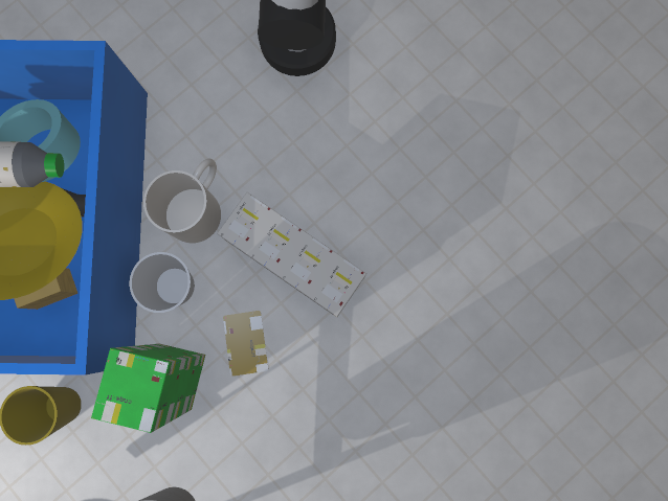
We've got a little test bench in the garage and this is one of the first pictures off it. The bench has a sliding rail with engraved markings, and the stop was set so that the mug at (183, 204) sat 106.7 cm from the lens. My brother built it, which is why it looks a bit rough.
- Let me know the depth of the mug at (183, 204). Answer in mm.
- 1067 mm
